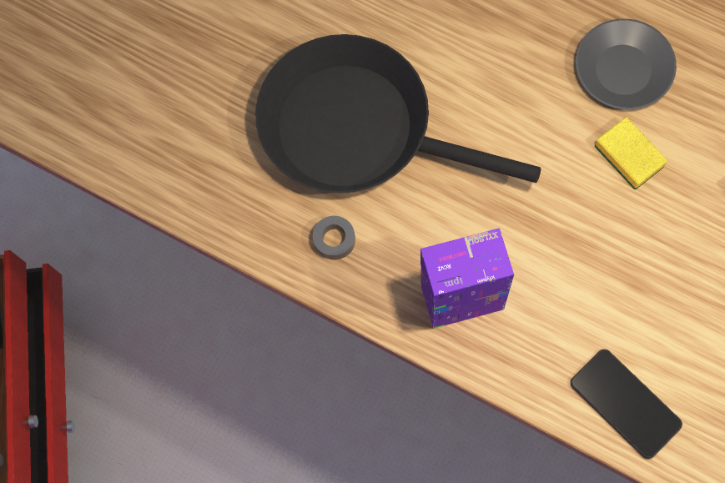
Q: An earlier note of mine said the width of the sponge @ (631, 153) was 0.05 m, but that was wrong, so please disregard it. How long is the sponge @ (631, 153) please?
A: 0.09 m
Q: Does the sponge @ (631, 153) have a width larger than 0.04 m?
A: yes
